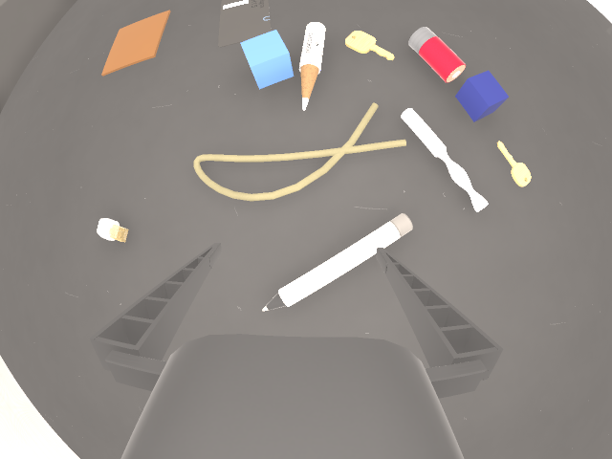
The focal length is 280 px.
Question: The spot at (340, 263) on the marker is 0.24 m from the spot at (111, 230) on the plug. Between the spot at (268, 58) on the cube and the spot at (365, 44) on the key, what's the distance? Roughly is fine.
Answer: It comes to 0.12 m.

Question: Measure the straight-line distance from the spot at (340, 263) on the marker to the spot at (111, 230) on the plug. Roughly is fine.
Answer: I'll go with the given 0.24 m.

